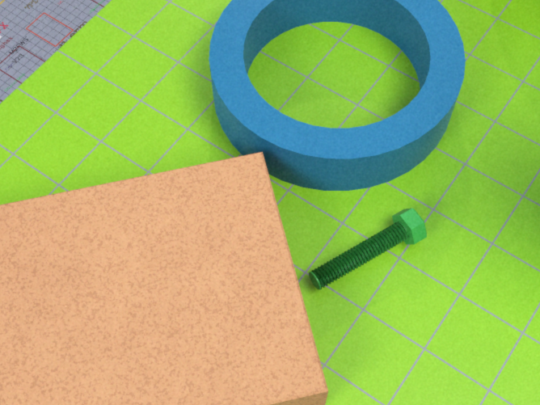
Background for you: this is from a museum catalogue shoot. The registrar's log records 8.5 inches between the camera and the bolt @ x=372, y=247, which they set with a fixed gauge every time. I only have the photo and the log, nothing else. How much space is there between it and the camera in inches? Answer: 8.5 inches
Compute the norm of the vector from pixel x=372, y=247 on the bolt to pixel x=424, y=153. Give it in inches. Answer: 1.5 inches
